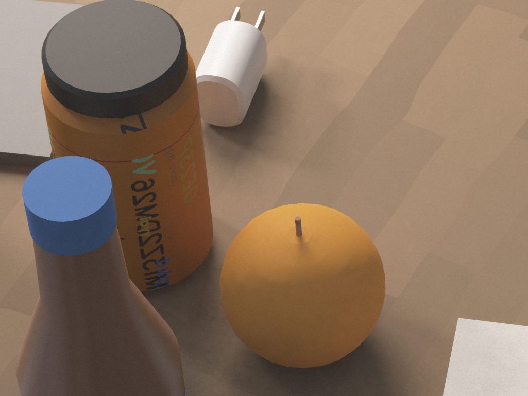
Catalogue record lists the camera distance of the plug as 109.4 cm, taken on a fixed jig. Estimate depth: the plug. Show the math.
Distance from the camera = 109.4 cm (from the question)
So the depth is 109.4 cm.
